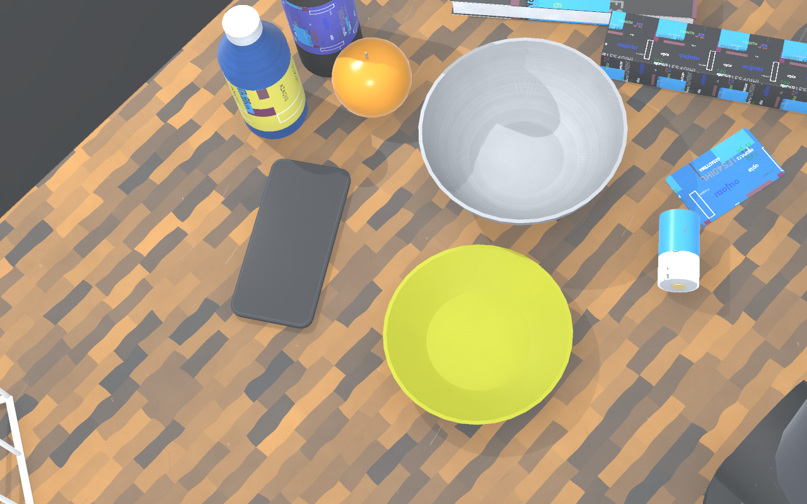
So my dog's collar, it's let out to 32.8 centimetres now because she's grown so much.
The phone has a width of 7.2 centimetres.
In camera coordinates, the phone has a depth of 112 centimetres.
